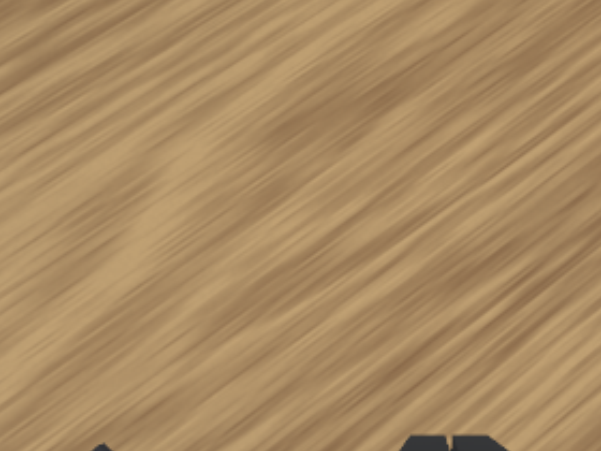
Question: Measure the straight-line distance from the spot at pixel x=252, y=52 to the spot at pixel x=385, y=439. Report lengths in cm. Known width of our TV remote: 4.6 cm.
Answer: Around 5.8 cm.

